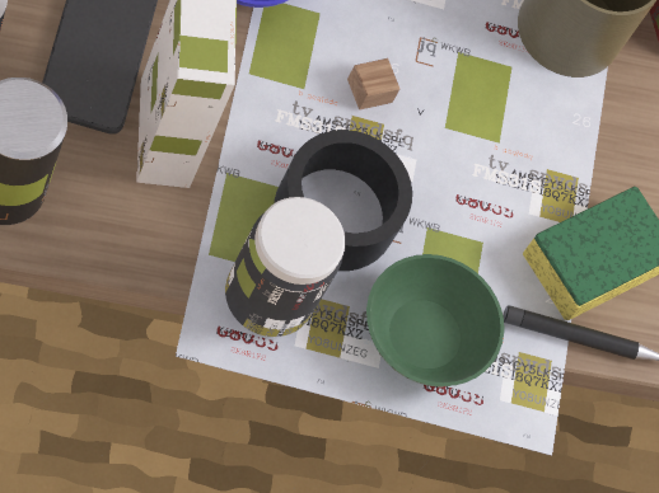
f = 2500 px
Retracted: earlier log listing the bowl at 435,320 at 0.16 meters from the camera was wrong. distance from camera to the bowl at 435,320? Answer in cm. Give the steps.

True size ≈ 10.3 cm
Endpoints: (368, 320), (503, 320)
Size in the image = 503 - 368 = 135 px
Distance = focal length × true size / size in the image = 2500 × 10.3 / 135 = 190.7 cm
